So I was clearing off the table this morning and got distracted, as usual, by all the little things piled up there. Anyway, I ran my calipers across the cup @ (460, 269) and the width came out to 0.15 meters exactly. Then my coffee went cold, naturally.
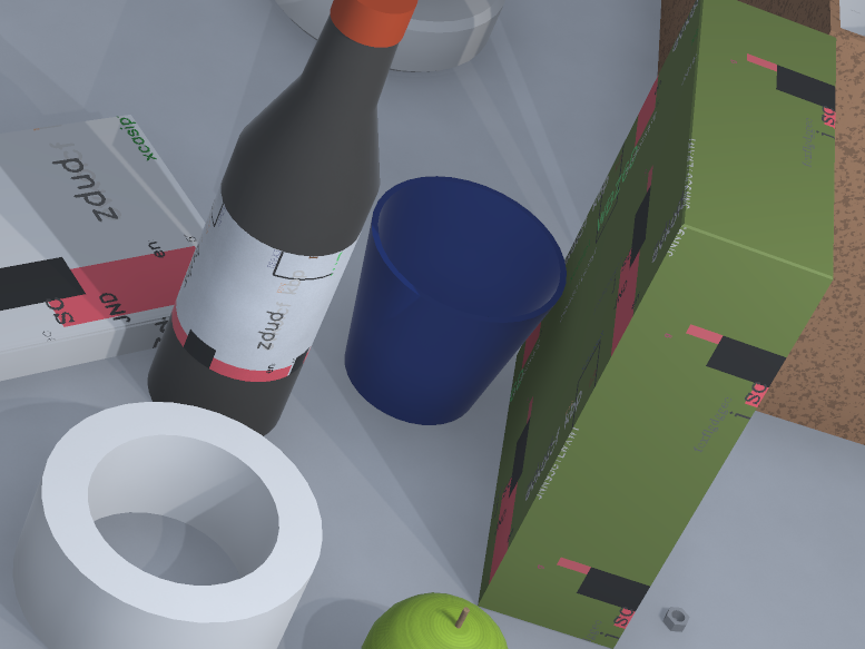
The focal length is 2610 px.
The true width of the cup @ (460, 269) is 0.15 meters.
